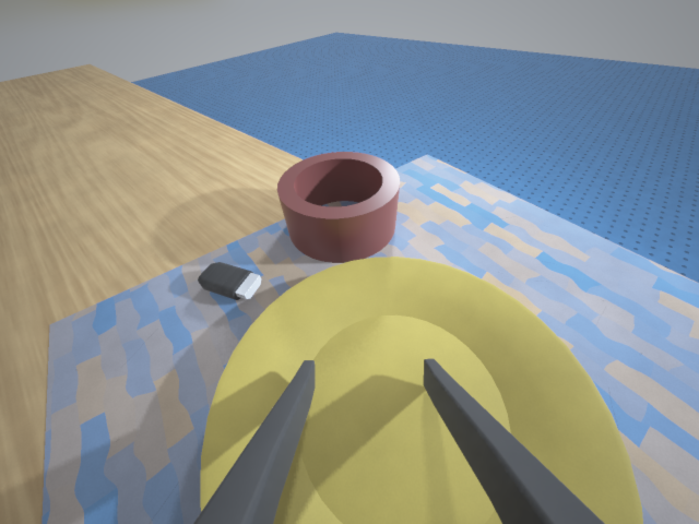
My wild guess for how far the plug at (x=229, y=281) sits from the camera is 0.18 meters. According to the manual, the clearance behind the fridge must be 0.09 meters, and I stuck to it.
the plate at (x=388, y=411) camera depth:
0.152 meters
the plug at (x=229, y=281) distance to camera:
0.21 meters
